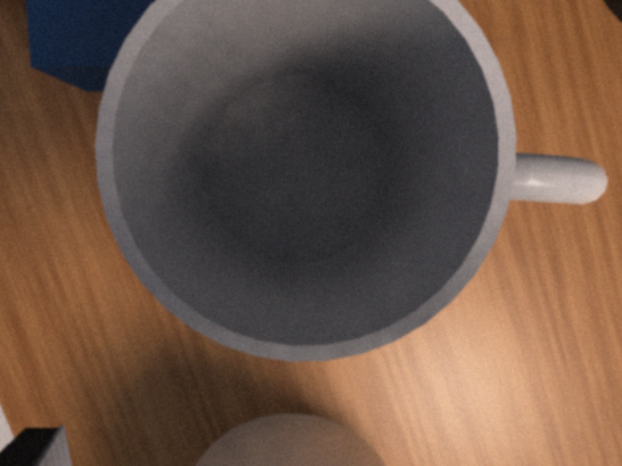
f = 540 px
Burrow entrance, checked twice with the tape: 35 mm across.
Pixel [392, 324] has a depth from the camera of 97 mm.
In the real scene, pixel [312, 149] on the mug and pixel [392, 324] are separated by 108 mm, point to point.
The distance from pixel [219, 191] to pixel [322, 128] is 43 mm.
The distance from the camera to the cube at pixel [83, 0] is 150 mm.
